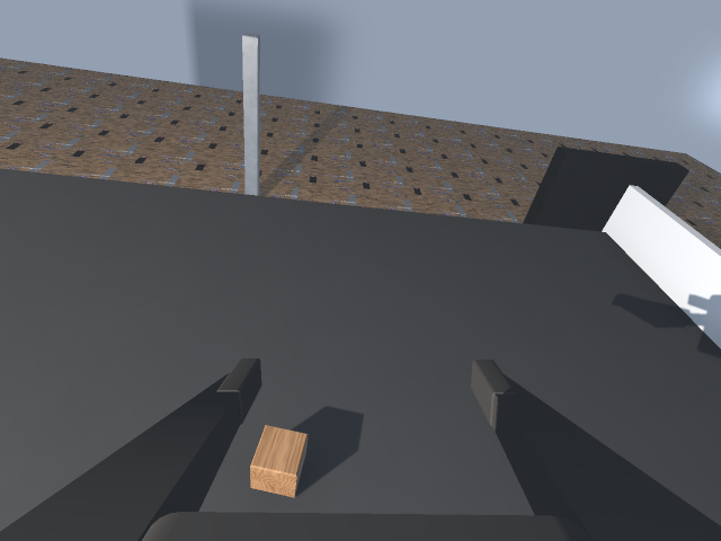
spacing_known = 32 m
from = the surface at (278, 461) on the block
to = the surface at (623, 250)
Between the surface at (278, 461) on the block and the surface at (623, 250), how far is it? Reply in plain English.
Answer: About 32 in, going by the photo. Is 32 m a typo?
